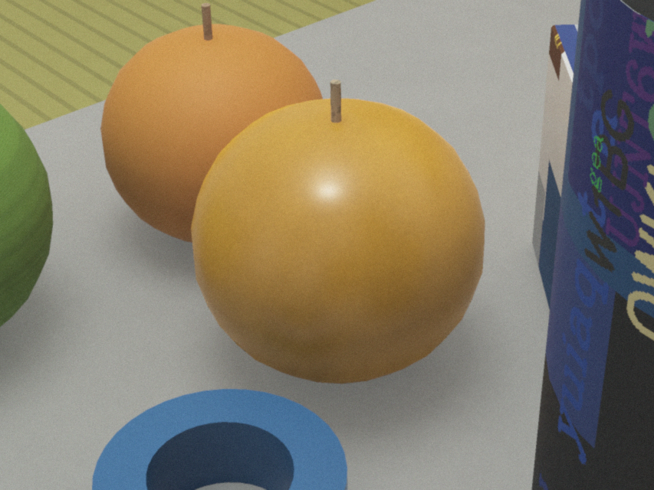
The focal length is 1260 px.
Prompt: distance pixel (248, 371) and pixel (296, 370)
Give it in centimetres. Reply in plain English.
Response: 2.8 cm

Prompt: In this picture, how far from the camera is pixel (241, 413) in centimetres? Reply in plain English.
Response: Approximately 28.7 cm.

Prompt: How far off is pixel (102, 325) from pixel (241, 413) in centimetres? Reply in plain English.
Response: Just about 7.5 cm.

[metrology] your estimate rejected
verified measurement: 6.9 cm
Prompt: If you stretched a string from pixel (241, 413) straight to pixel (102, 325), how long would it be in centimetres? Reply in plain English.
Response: I'll go with the given 6.9 cm.

